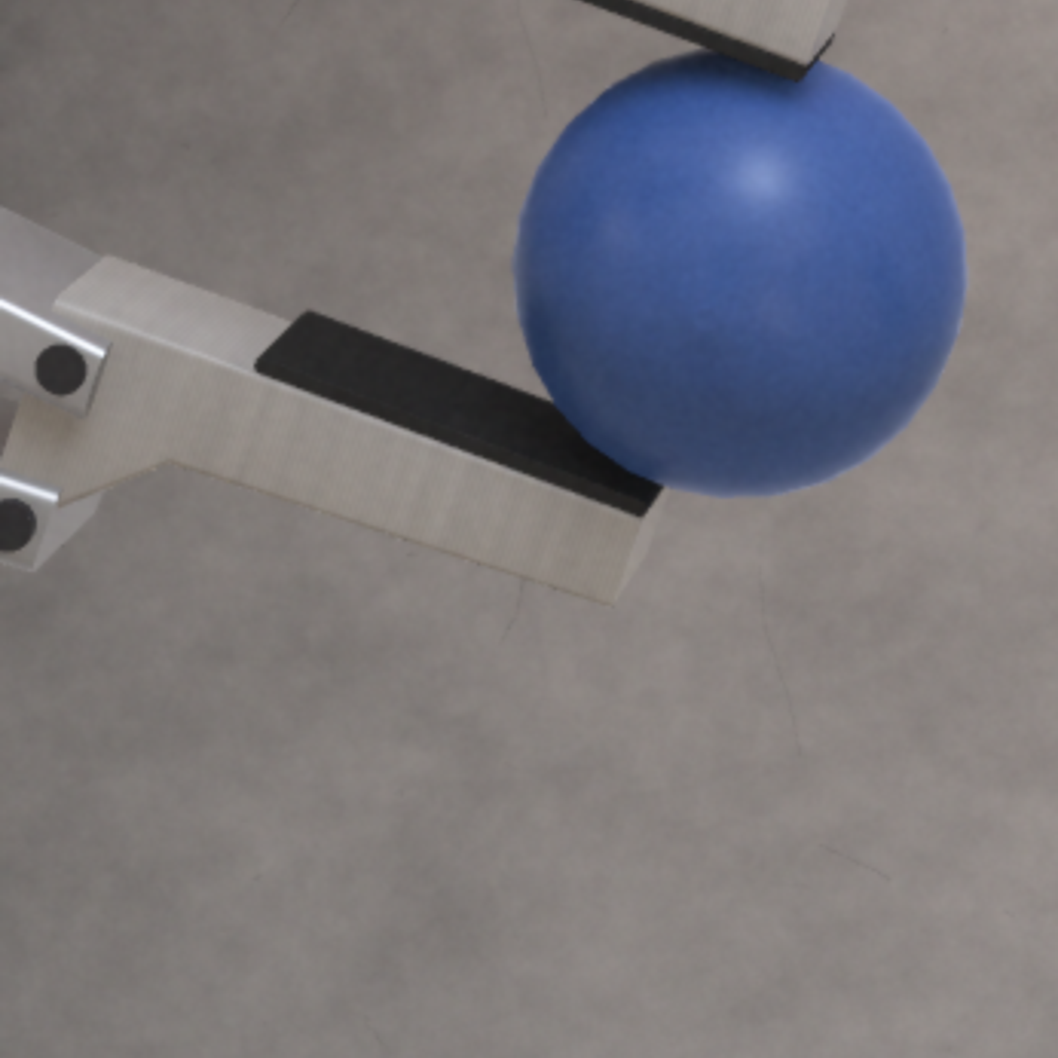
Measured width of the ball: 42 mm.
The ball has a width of 42 mm.
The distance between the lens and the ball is 575 mm.
